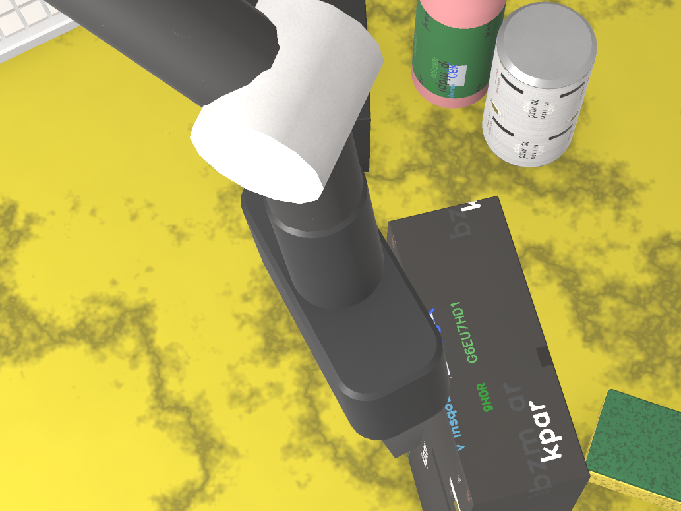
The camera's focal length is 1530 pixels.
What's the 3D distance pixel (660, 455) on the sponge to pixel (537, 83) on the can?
approximately 10 inches
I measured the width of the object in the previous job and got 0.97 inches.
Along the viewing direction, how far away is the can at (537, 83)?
approximately 38.9 inches
